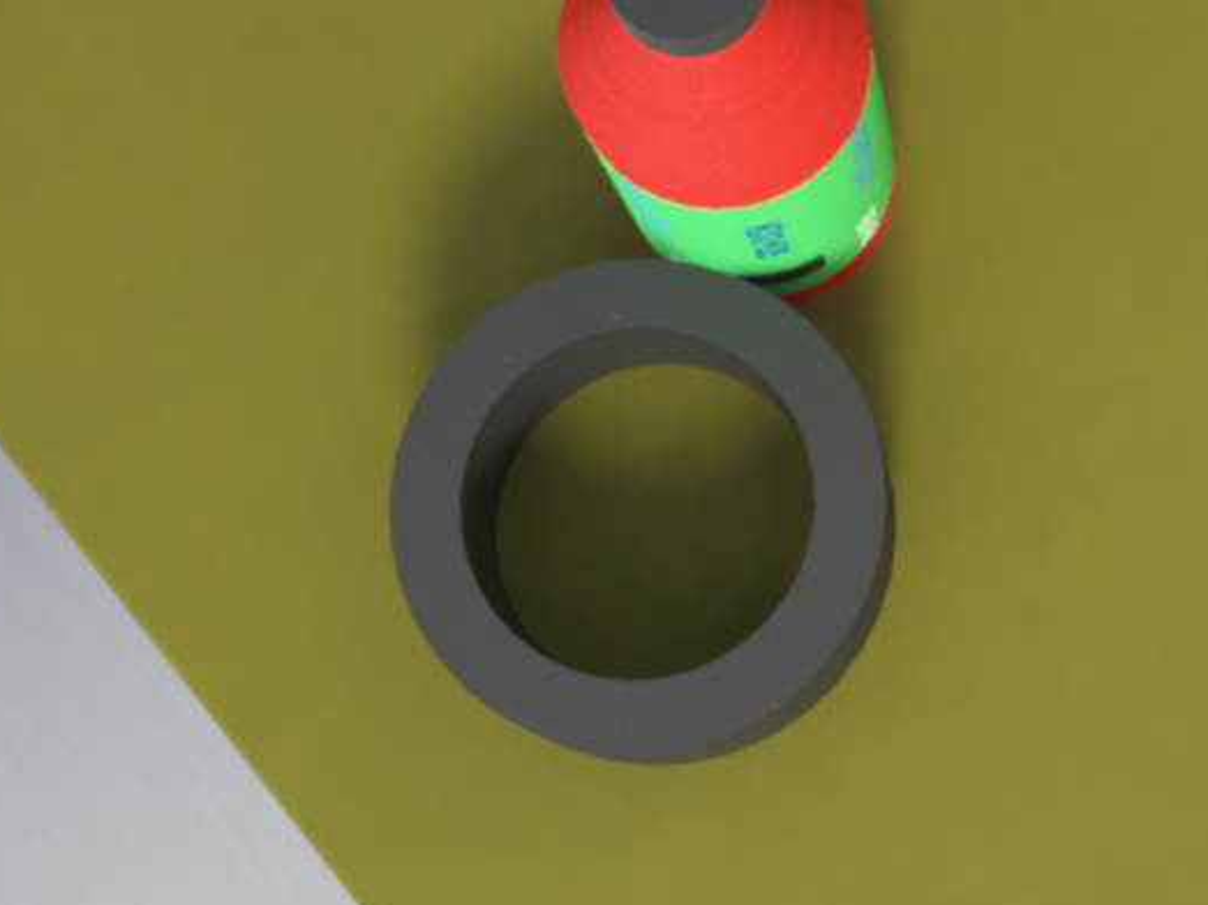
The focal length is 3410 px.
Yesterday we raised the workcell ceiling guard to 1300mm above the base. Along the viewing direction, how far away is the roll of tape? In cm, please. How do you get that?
True span ≈ 11.0 cm
Opposite edges: (418, 395), (874, 624)
Span in pixels = √((874 − 418)² + (624 − 395)²) = 510 px
Distance from the camera = focal length × true span / span in pixels = 3410 × 11.0 / 510 = 73.5 cm
